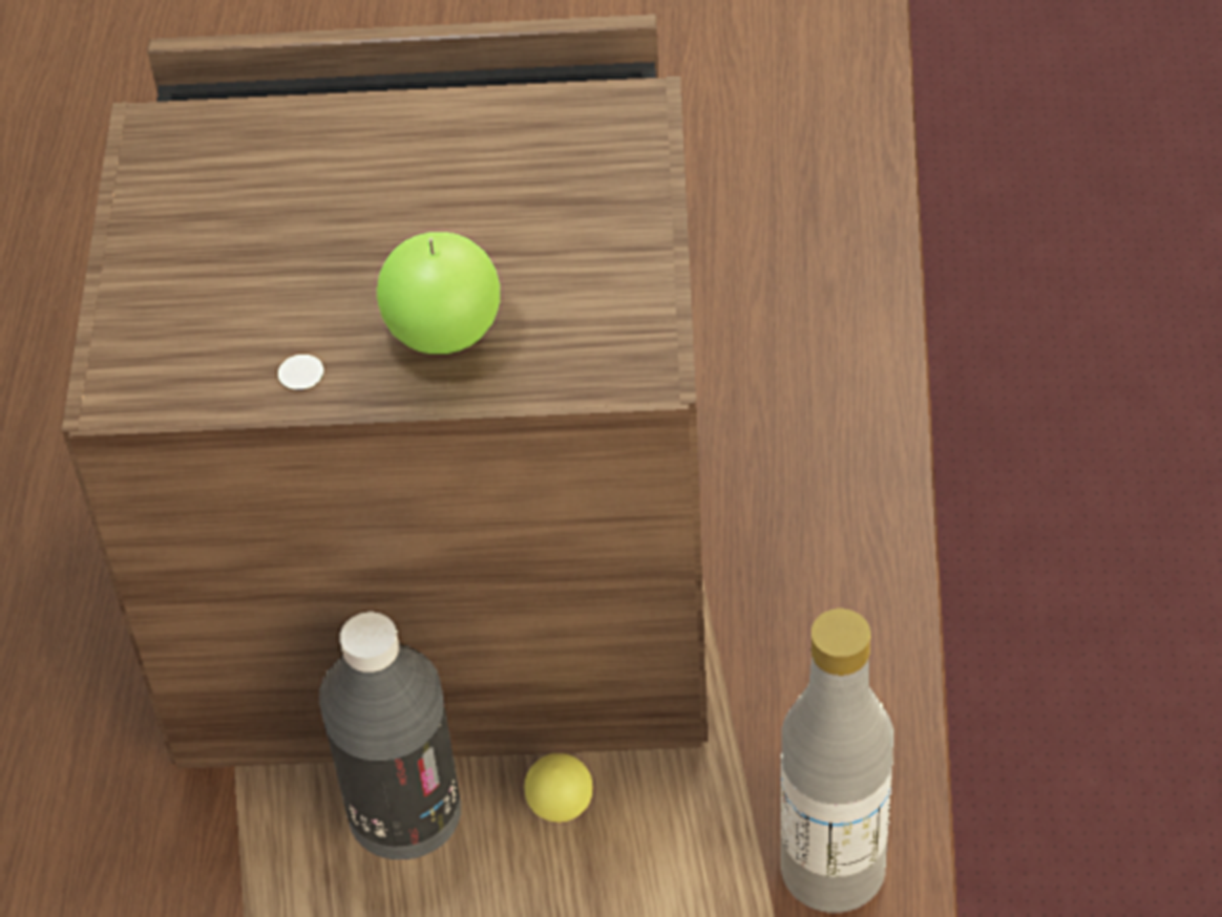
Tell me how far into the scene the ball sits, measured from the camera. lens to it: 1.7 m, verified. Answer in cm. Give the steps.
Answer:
Distance = 170.0 cm (your figure)
No estimate is needed, so the answer is 170.0 cm.
